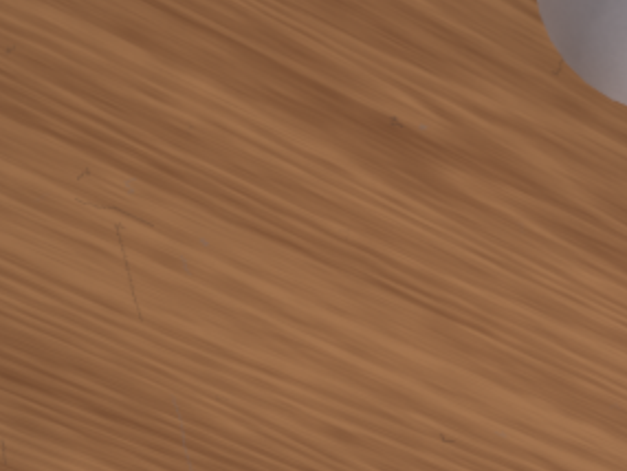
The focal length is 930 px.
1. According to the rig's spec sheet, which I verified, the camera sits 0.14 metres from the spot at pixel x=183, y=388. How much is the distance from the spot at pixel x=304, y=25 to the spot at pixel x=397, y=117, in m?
0.016
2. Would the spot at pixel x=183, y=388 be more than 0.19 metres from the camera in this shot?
no
